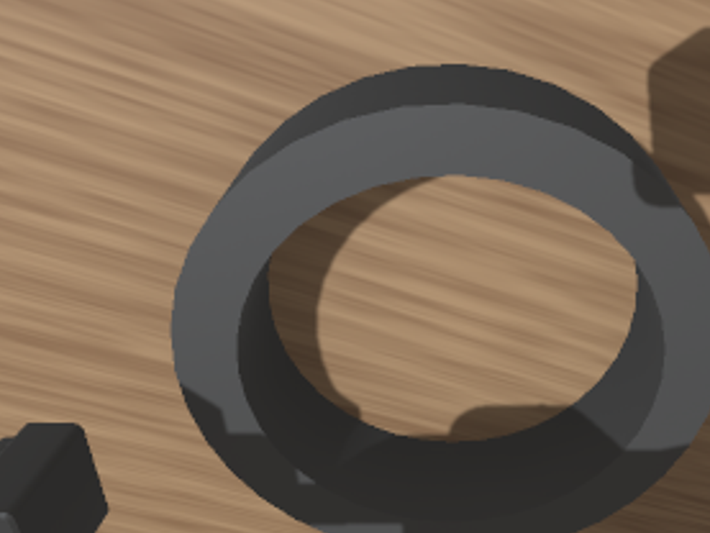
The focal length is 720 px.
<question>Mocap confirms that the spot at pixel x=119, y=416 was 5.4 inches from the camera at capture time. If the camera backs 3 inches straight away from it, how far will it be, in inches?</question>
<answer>8.4 inches</answer>
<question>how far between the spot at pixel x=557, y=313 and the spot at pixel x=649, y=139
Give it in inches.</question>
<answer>1.3 inches</answer>
